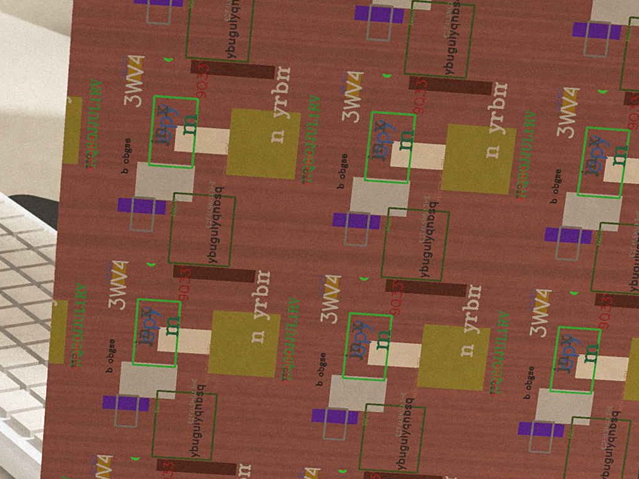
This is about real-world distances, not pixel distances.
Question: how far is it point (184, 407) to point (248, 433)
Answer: approx. 23mm

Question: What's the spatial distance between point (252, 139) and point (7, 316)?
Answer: approx. 327mm

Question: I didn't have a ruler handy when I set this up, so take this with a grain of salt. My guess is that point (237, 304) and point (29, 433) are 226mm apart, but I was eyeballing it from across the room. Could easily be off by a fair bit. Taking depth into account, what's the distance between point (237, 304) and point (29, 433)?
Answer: approx. 206mm

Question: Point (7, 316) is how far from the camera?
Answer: approx. 1137mm

